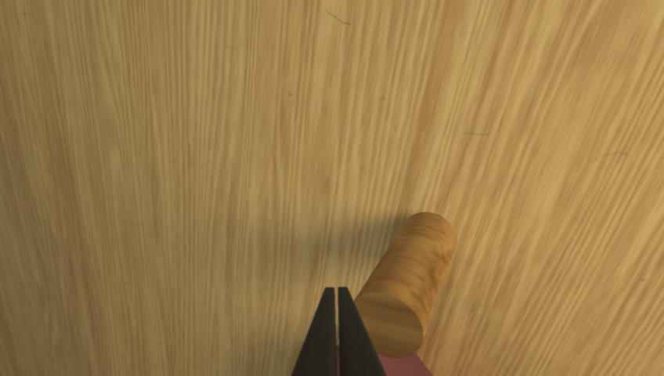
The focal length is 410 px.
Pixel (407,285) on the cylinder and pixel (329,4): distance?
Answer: The vector from pixel (407,285) on the cylinder to pixel (329,4) has a length of 12cm.
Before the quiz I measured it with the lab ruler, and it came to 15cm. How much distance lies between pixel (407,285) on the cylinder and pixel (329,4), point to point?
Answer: Going straight from pixel (407,285) on the cylinder to pixel (329,4) covers 15cm.
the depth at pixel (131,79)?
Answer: Along the camera's viewing axis, pixel (131,79) is 30.1cm out.
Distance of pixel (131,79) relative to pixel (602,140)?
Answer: In the real scene, pixel (602,140) and pixel (131,79) are separated by 29.8cm, point to point.
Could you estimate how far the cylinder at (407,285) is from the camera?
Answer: The cylinder at (407,285) sits 17.6cm from the camera.
